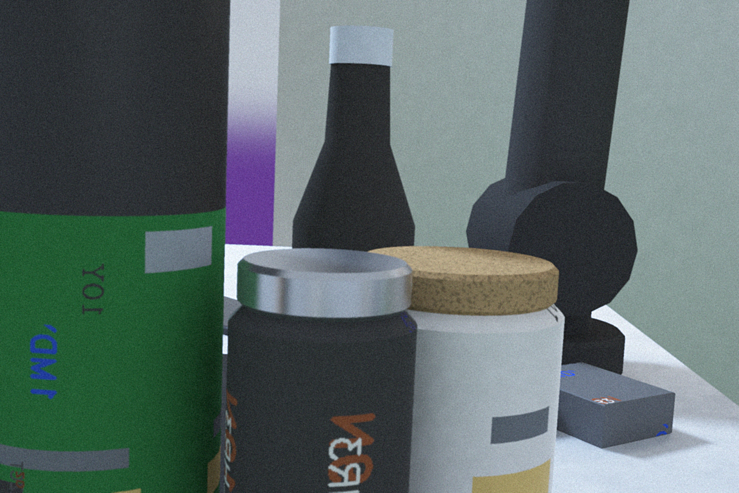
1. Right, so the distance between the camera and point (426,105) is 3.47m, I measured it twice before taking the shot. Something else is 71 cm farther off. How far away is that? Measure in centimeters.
418 cm
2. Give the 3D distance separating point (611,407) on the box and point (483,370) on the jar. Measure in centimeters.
18.8 cm
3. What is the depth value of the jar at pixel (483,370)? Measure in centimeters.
24 cm
